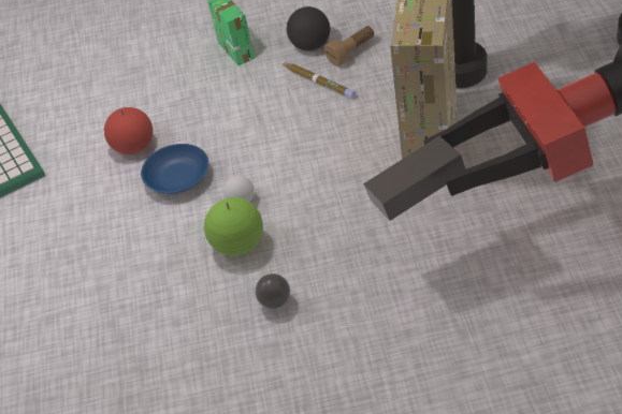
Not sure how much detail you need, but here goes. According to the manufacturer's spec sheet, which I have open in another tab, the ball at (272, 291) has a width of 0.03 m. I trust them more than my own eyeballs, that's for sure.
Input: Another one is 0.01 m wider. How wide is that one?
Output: That would be 0.04 m.
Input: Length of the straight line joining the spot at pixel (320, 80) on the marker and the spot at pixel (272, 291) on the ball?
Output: It comes to 0.3 m.
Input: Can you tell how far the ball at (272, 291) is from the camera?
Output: Depth: 0.93 m.
